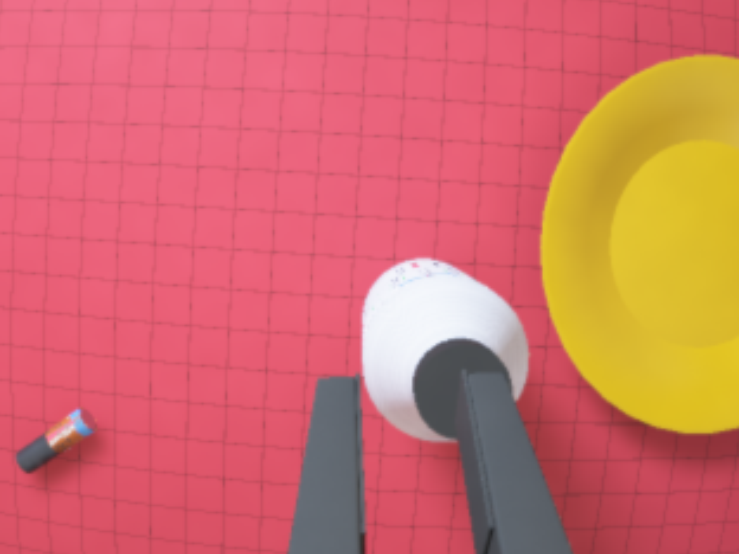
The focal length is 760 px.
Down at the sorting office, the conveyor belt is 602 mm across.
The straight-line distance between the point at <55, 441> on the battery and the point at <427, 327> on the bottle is 231 mm.
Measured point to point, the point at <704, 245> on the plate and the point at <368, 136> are 187 mm apart.
